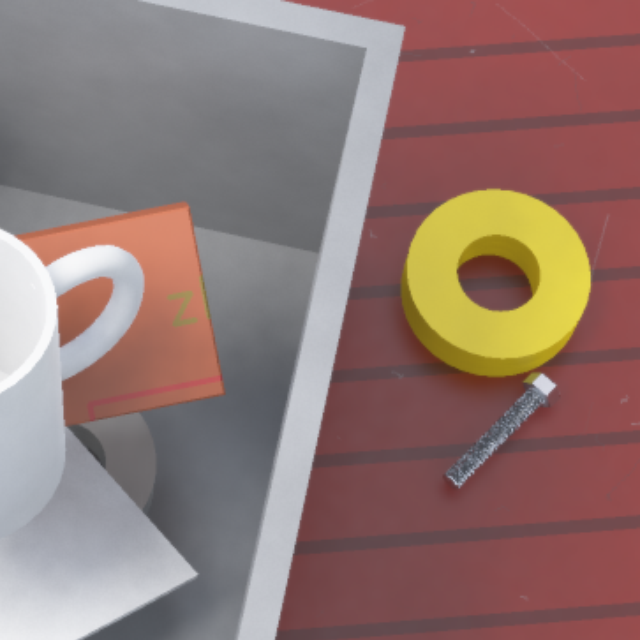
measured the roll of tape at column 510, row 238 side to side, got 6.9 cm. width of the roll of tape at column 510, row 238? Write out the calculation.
Actual size ≈ 6.9 cm, as given
Answer: 6.9 cm
